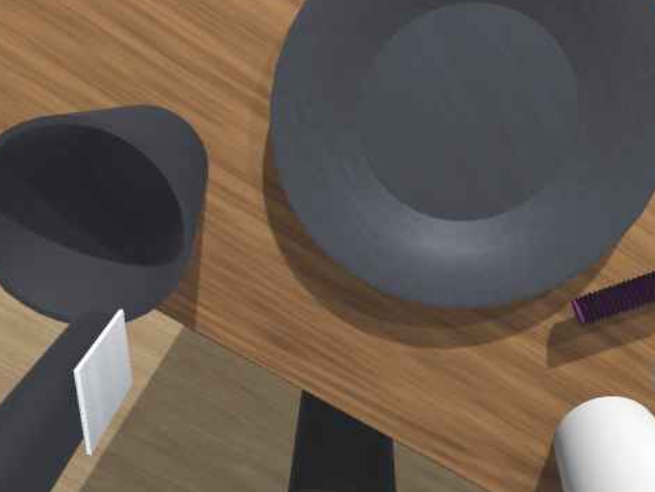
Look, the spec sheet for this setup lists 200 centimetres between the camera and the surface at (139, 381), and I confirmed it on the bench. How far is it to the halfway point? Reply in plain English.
Going by the figure you gave, it's 100 centimetres.
